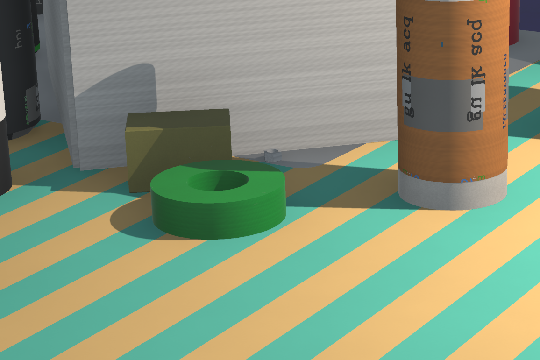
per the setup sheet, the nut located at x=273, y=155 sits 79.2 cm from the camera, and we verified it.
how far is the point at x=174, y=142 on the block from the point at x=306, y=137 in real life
The segment joining the point at x=174, y=142 on the block and the point at x=306, y=137 has a length of 9.2 cm.
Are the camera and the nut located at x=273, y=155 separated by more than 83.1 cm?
no
